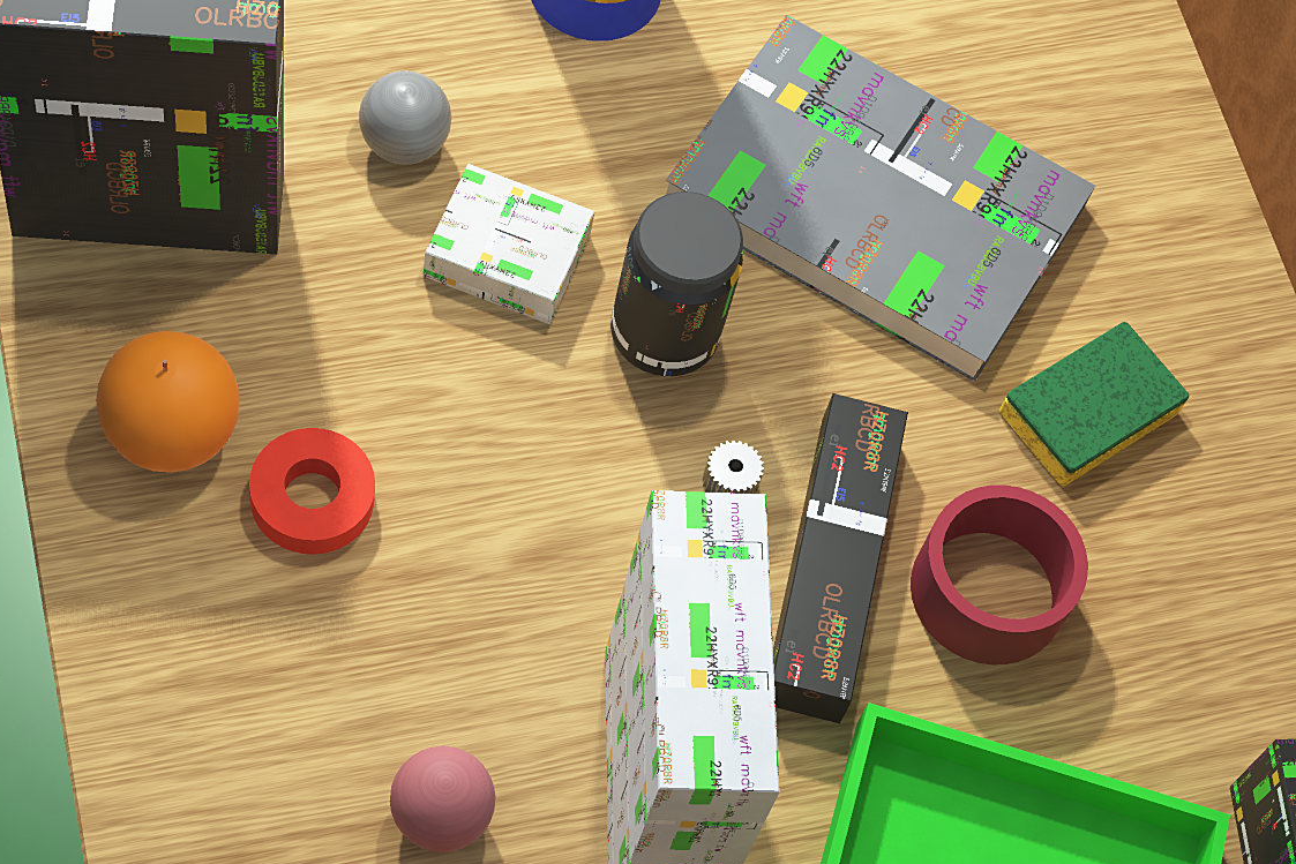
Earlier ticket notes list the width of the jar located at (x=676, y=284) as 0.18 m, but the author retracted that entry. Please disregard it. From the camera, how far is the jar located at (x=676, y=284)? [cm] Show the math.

Real size ≈ 6.4 cm
Edges: (622, 267), (730, 300)
Size in the image = √((730 − 622)² + (300 − 267)²) = 113 px
Focal length ≈ 2580 px
Distance from the camera = focal length × real size / size in the image = 2580 × 6.4 / 113 = 146.1 cm
